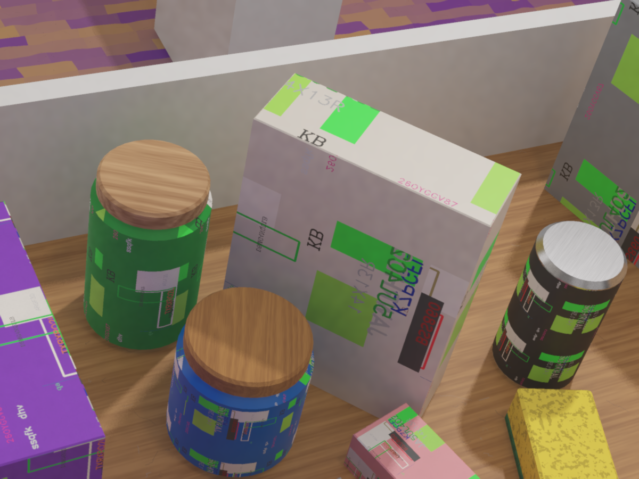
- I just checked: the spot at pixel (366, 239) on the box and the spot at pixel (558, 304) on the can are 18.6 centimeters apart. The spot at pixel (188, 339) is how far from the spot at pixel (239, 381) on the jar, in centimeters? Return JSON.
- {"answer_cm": 5.1}
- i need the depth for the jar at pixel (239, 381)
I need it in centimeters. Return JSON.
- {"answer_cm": 89.1}
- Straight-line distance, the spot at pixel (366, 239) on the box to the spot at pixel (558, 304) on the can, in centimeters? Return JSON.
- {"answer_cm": 18.6}
